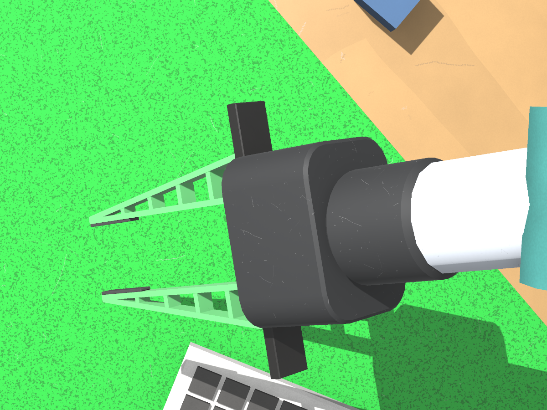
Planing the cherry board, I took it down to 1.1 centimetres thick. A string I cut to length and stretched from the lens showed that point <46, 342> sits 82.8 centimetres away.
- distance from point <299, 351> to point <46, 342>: 28.4 centimetres
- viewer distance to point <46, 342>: 82.8 centimetres
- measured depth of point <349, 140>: 56.4 centimetres
